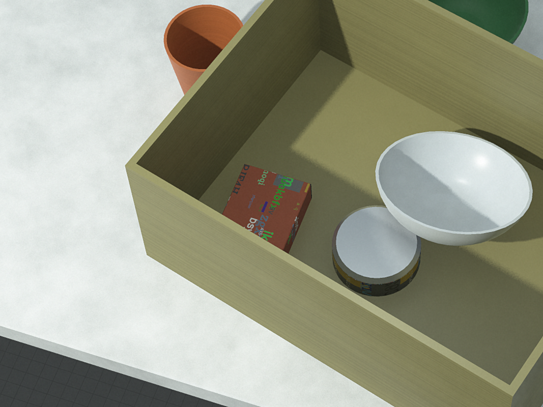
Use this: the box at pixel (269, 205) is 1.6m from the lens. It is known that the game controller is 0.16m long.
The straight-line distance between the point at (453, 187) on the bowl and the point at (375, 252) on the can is 0.11m.
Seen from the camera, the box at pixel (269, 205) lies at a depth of 1.6m.
